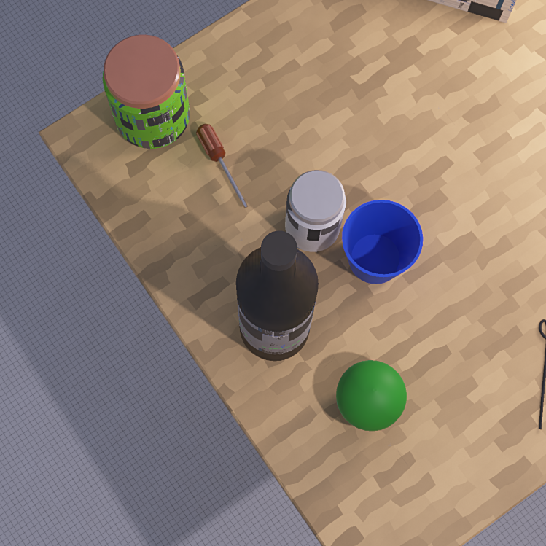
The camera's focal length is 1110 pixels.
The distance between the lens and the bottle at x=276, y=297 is 98 centimeters.
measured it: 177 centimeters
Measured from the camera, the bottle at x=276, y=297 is 177 centimeters away.
